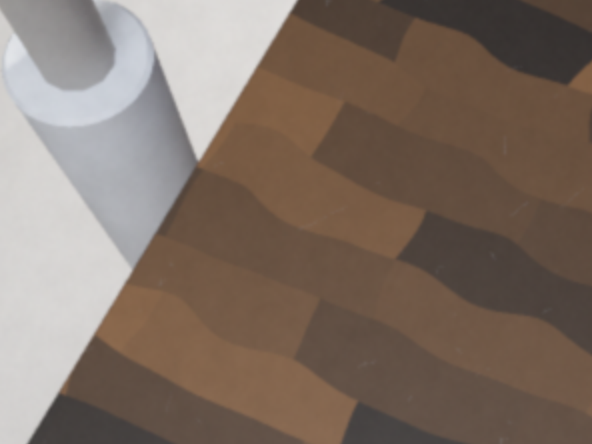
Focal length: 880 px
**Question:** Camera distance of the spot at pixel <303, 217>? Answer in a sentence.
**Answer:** I'd say 518 mm.

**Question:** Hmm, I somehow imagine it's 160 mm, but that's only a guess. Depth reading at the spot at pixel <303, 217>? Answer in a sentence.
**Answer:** The camera is 518 mm from the spot at pixel <303, 217>.

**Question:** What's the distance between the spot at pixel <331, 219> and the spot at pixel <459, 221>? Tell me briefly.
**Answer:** Roughly 75 mm in a straight line.

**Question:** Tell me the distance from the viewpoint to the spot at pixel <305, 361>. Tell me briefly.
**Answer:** 482 mm from the camera.

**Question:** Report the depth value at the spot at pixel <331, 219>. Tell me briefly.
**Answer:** Roughly 516 mm.

